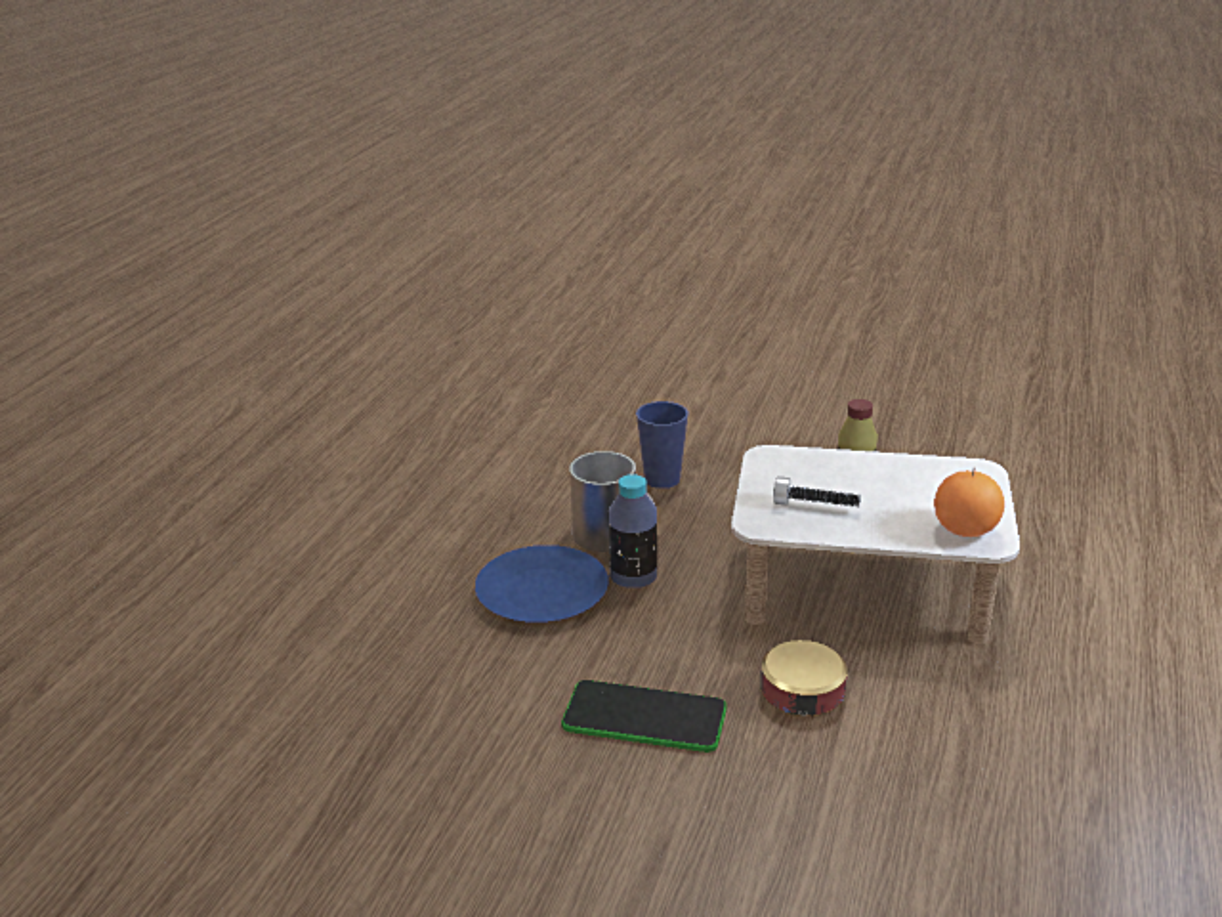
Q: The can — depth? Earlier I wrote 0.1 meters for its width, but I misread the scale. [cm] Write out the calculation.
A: Physical size ≈ 8.0 cm
Endpoints: (763, 674), (845, 682)
Apparent size = √((845 - 763)² + (682 - 674)²) = 82 px
Focal length ≈ 1300 px
Depth = focal length · physical size / apparent size = 1300 · 8.0 / 82 = 126.8 cm
